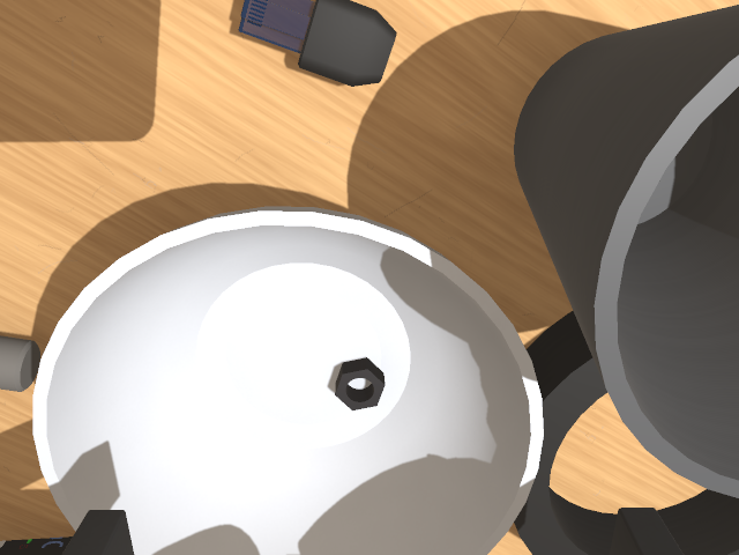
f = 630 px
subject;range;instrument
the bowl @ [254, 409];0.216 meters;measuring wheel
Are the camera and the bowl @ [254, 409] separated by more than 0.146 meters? Yes
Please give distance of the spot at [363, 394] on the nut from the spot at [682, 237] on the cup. 0.108 meters
